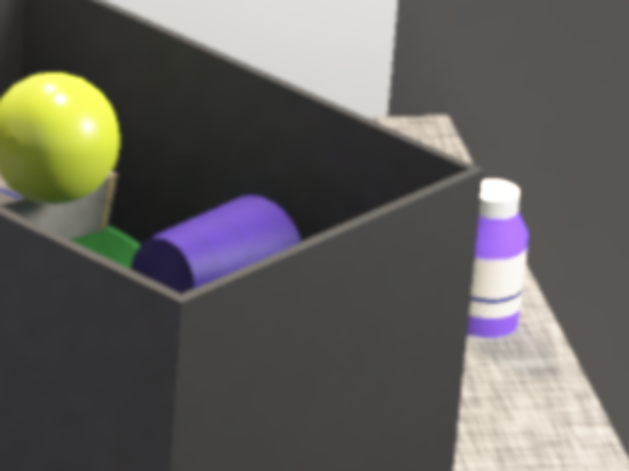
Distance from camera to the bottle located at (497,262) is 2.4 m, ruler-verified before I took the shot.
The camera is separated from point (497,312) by 2.4 m.
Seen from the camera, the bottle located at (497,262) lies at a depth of 2.4 m.
